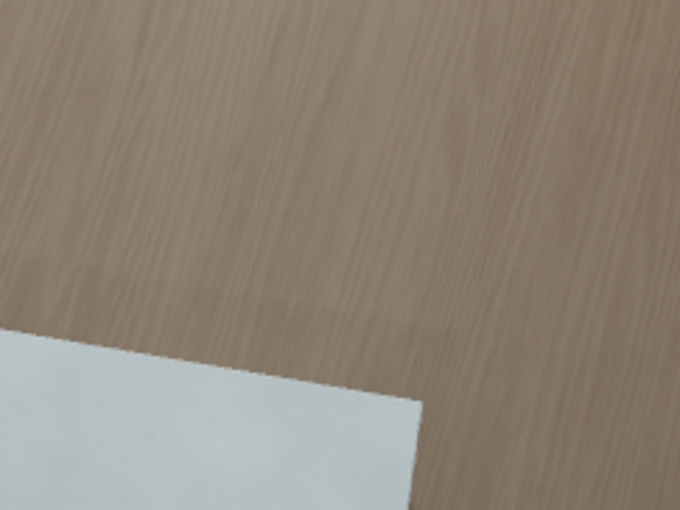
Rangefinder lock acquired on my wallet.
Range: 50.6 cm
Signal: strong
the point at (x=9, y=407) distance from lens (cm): 33.9
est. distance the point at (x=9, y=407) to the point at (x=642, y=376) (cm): 22.6
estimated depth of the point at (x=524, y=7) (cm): 43
